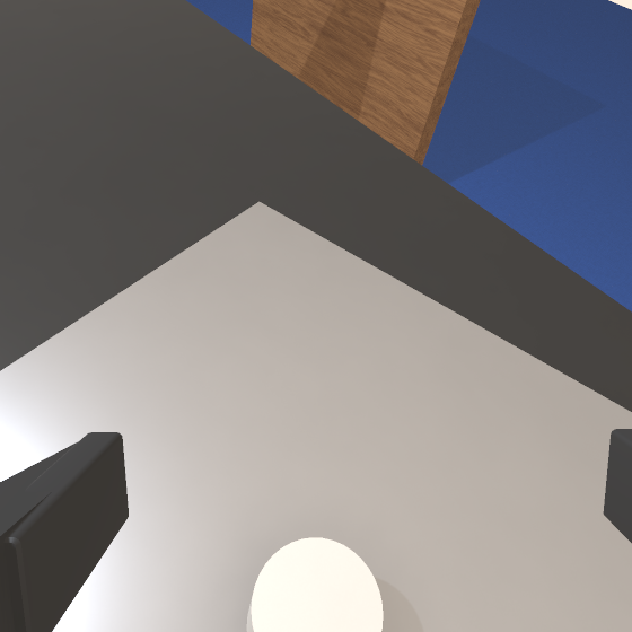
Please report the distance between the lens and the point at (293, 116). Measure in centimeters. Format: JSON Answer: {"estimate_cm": 52.2}
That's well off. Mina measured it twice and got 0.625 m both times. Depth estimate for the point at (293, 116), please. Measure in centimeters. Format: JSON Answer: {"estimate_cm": 62.5}
